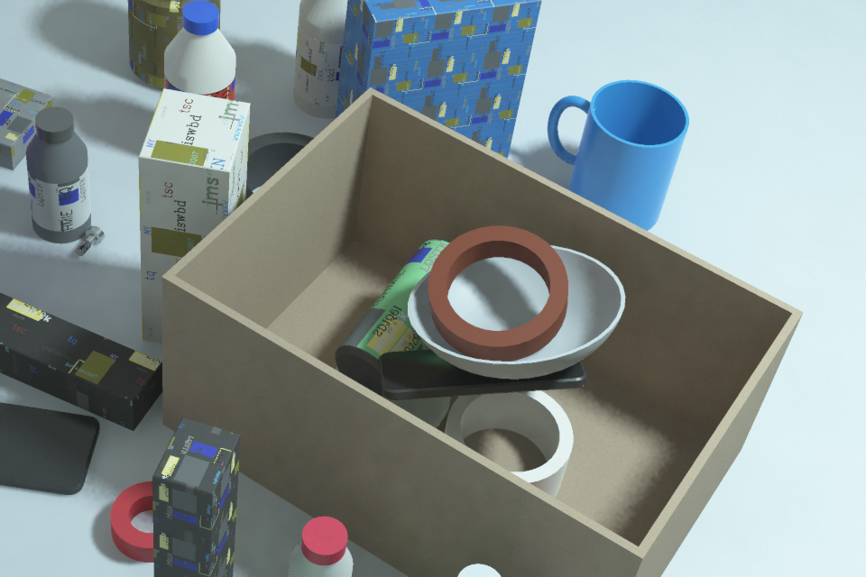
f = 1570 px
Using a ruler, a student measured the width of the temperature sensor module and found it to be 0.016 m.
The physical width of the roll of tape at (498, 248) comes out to 0.1 m.
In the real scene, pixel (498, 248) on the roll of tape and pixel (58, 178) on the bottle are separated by 0.37 m, point to point.
